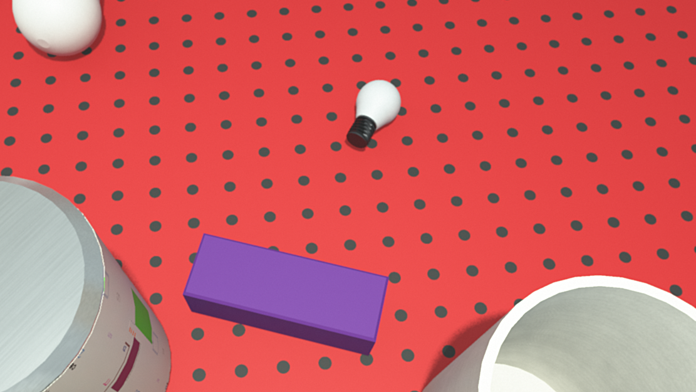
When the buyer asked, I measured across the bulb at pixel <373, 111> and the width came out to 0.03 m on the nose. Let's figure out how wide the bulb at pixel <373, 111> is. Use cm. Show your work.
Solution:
Real size = 3.0 cm (as stated)
There's nothing to calculate: the width is 3.0 cm.
